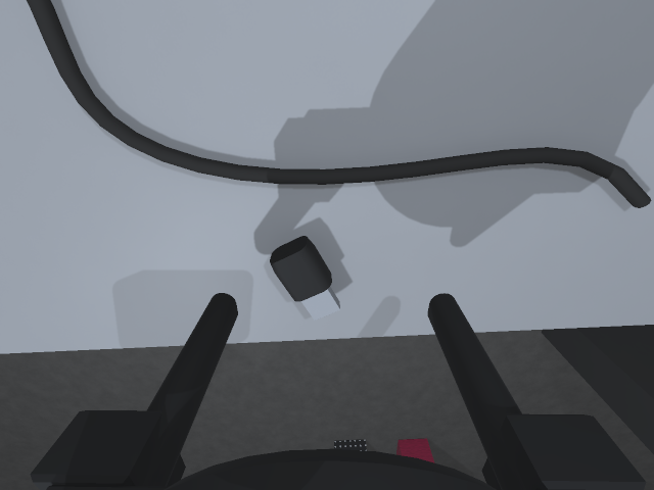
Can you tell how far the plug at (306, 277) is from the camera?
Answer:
It's roughly 13.6 cm from the lens.
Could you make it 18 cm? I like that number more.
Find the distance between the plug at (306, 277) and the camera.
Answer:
13.6 cm or so.
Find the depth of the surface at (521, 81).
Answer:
Looks like 11.6 cm.
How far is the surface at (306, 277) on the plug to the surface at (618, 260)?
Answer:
I'd say 16.6 cm.
